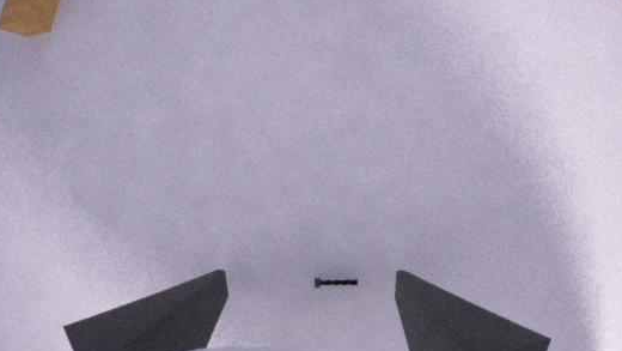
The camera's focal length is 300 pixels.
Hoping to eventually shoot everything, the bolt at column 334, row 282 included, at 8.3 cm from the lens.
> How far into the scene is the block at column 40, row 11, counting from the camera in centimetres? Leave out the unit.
11.4
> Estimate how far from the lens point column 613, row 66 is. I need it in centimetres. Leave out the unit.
11.3
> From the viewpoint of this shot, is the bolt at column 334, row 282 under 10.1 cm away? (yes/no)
no
